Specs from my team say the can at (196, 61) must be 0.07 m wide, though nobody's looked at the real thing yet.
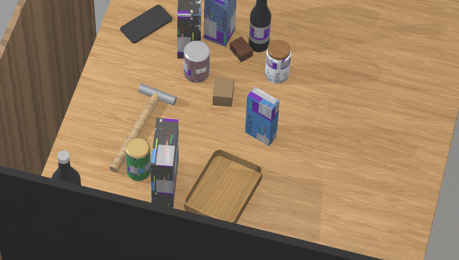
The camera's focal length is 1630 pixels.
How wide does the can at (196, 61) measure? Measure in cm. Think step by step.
Distance from the camera ~ 457.6 cm
Endpoints: (183, 61), (209, 61)
Apparent size = 209 - 183 = 26 px
True size = distance from the camera * apparent size / focal length = 457.6 * 26 / 1630 = 7.3 cm
